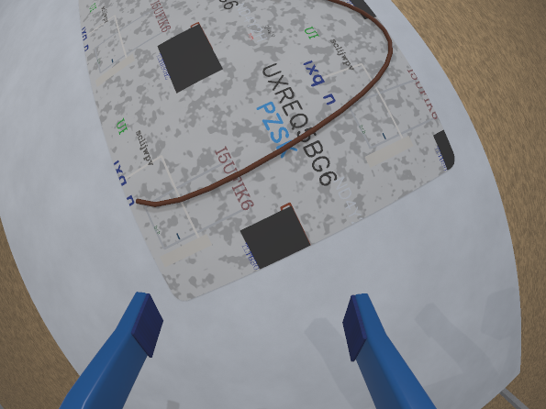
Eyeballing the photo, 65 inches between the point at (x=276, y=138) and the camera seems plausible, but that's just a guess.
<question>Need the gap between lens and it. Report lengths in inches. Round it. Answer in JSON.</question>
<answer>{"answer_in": 8}</answer>
